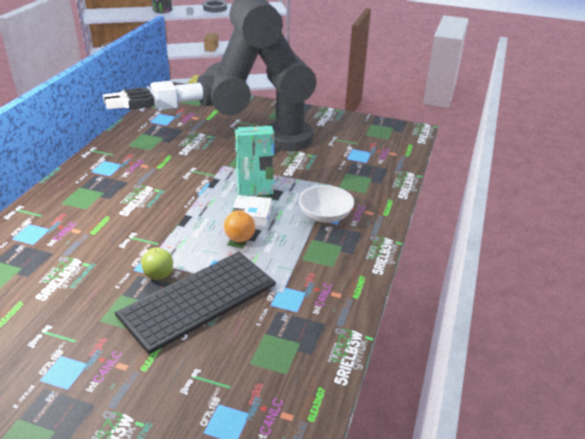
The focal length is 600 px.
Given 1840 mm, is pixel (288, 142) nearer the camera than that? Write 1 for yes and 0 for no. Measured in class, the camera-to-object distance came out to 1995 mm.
0
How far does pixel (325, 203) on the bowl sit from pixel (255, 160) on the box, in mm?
240 mm
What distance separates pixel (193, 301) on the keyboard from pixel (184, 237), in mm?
275 mm
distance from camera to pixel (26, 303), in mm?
1405 mm
